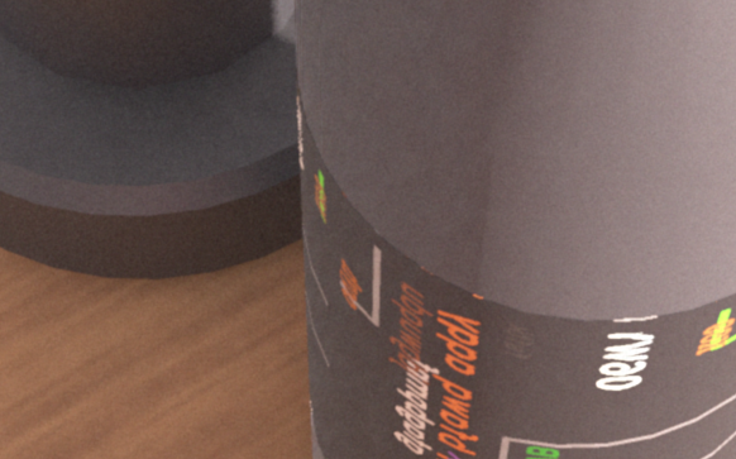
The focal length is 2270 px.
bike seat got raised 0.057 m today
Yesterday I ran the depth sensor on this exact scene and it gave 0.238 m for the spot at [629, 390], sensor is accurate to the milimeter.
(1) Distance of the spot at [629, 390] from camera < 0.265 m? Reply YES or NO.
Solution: YES
